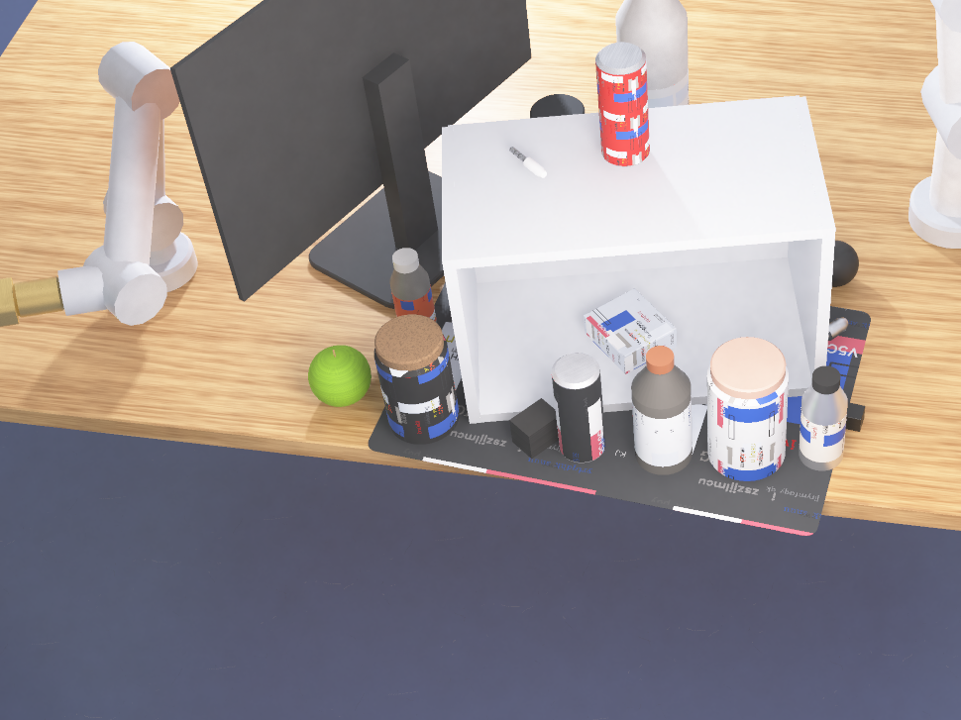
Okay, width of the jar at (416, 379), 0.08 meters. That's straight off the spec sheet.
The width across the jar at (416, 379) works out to 0.08 meters.
